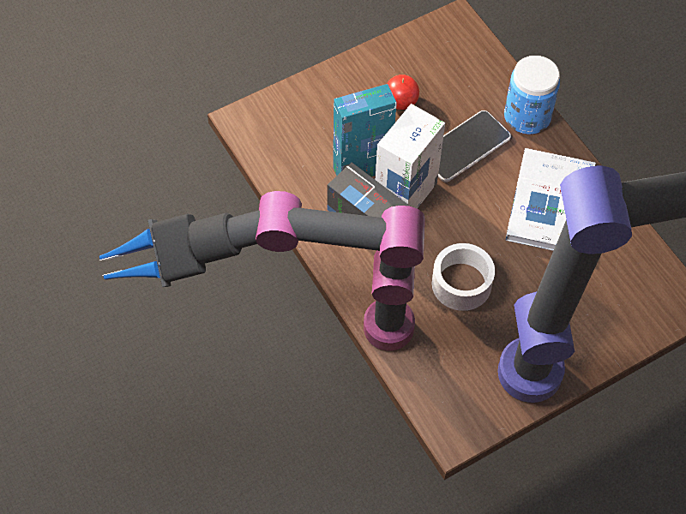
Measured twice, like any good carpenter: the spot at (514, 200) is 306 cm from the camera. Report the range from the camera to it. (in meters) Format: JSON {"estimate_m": 3.06}
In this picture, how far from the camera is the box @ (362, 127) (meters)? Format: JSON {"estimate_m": 2.93}
